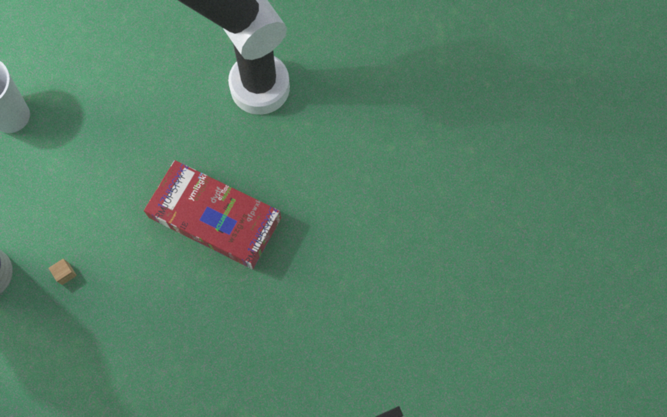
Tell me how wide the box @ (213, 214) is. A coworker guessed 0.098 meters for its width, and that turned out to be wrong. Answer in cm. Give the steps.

Depth ≈ 103.8 cm
Opposite edges: (198, 242), (226, 185)
Size in the image = √((226 - 198)² + (242 - 185)²) = 64 px
Focal length ≈ 750 px
True size = depth · size in the image / focal length = 103.8 · 64 / 750 = 8.9 cm
